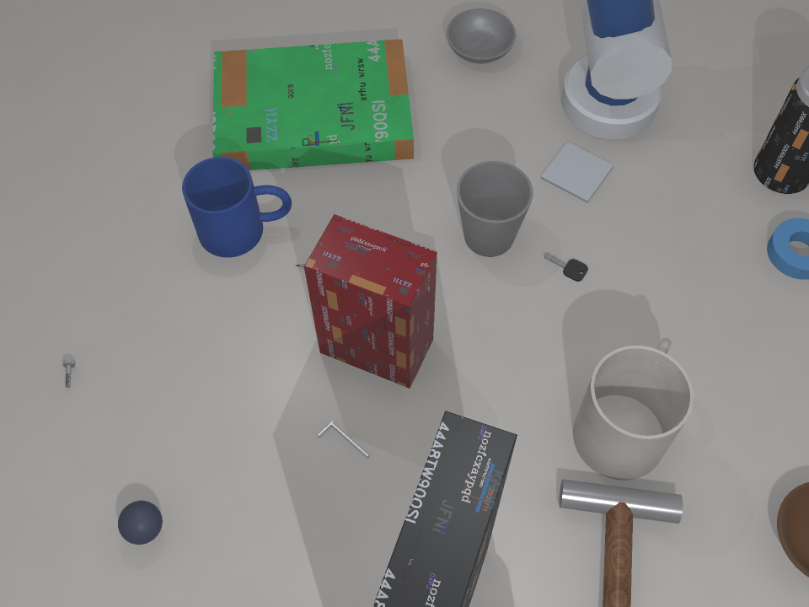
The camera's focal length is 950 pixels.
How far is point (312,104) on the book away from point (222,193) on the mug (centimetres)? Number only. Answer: 15.1
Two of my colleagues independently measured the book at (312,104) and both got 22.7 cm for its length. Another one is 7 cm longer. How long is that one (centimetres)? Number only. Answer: 29.7
